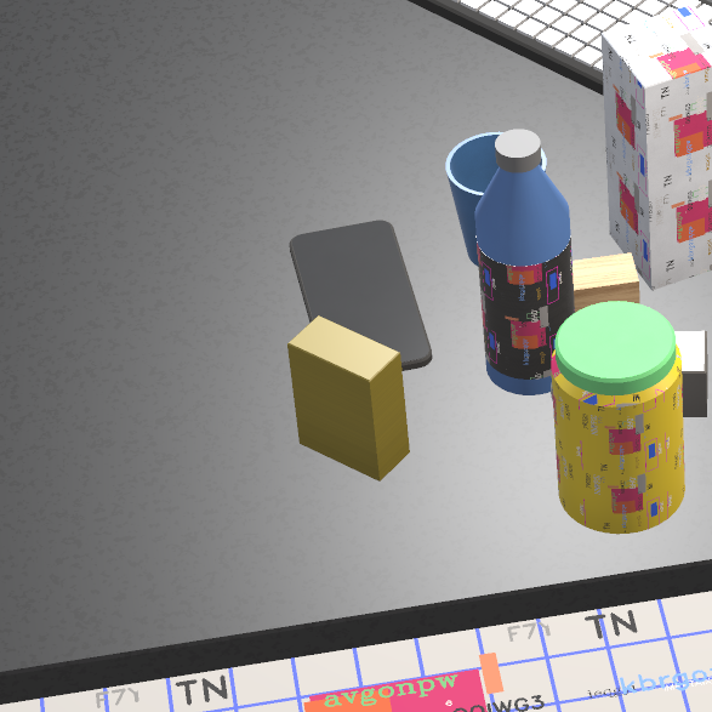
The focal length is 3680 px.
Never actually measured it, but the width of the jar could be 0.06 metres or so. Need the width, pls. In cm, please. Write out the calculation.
Depth ≈ 237.7 cm
Opposite edges: (554, 420), (681, 414)
Size in the image = √((681 − 554)² + (420 − 414)²) = 127 px
True size = depth × size in the image ÷ focal length = 237.7 × 127 ÷ 3680 = 8.2 cm
